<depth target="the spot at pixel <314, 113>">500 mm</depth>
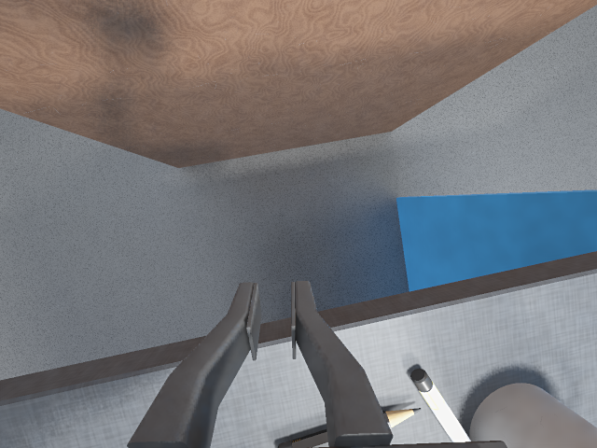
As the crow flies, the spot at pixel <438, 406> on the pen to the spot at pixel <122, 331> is 993 mm.
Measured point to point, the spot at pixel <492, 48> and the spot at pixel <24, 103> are 614 mm apart.
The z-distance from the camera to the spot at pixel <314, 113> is 500 mm.
